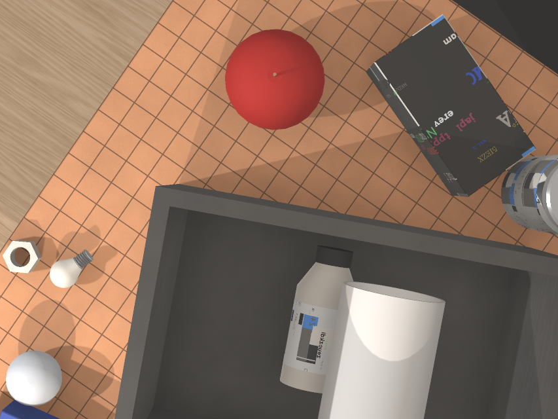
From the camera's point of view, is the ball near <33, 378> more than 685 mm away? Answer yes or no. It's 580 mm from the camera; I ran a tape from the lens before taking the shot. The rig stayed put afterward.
no
